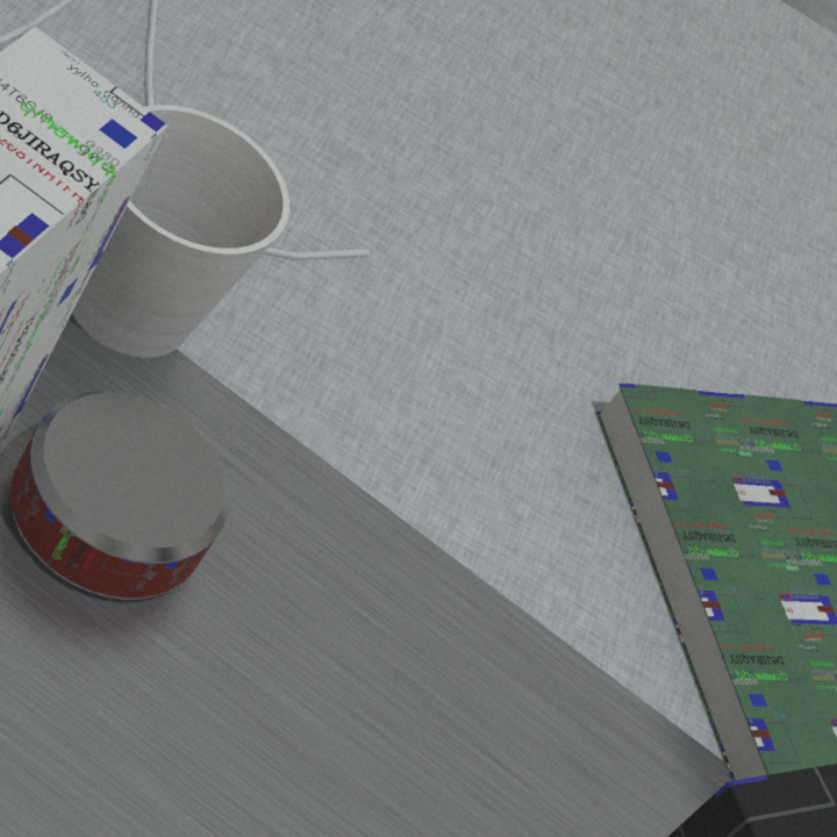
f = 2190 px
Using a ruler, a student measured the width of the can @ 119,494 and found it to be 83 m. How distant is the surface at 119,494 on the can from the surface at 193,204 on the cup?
169 millimetres
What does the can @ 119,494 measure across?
That 83 m doesn't fit this picture. I'd estimate 83 millimetres.
